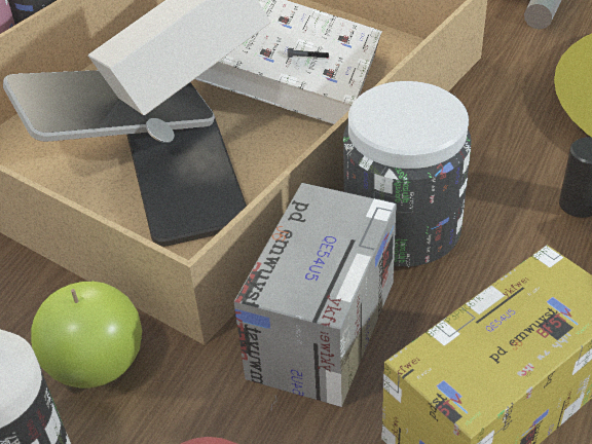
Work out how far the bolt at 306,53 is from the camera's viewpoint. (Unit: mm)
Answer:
760 mm
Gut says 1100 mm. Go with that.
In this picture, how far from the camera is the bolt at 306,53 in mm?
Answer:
760 mm
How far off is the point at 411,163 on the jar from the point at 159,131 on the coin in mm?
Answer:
227 mm
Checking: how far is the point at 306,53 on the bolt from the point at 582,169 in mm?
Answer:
253 mm
